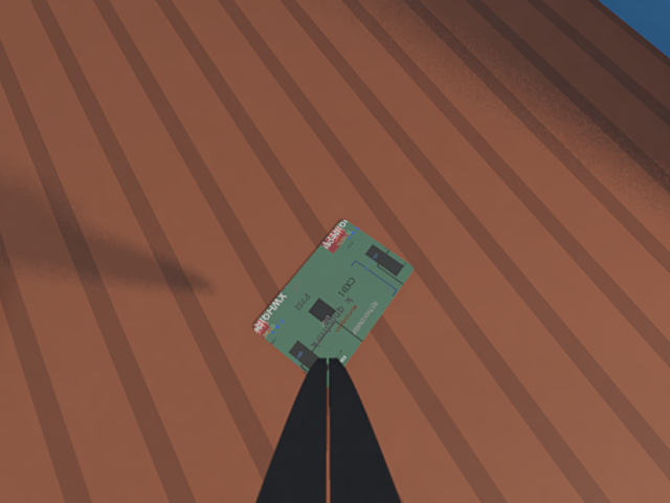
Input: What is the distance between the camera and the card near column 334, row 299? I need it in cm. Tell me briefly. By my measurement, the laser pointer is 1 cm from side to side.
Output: About 21.3 cm.
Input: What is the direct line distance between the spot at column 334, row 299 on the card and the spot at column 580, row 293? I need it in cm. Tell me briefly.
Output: Somewhere around 14.5 cm.
